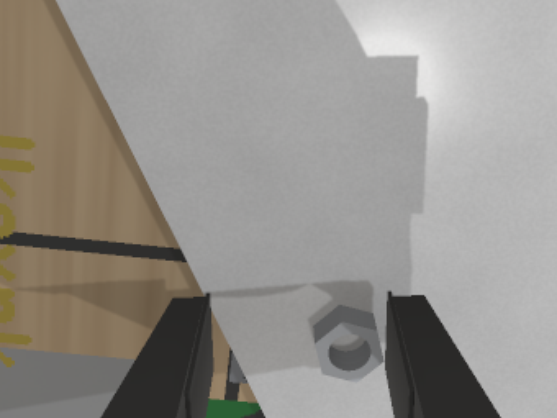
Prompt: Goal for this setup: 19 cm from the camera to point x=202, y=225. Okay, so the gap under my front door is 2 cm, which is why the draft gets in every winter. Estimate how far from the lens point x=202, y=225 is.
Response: About 15.3 cm.

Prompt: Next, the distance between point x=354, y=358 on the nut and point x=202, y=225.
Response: About 4.3 cm.

